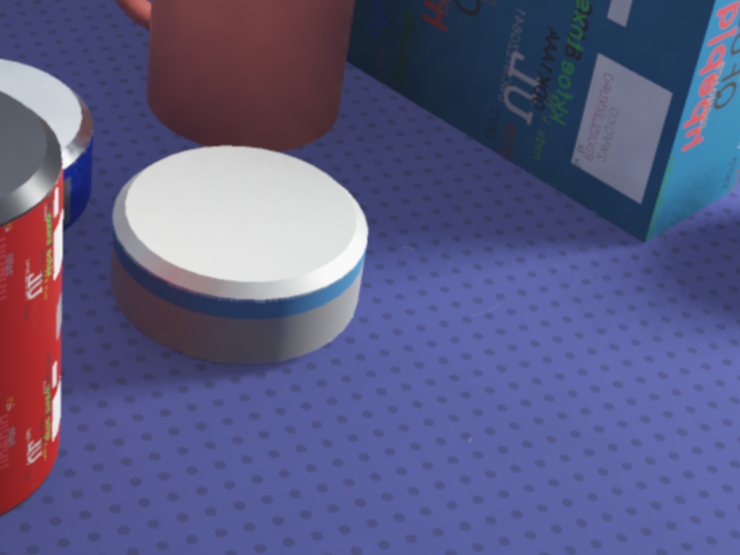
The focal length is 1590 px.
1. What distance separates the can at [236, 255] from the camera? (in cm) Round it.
around 51 cm
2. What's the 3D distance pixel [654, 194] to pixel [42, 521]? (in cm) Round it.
around 26 cm
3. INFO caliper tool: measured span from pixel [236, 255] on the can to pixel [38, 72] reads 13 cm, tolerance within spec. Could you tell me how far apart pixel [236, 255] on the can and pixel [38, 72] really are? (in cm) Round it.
13 cm
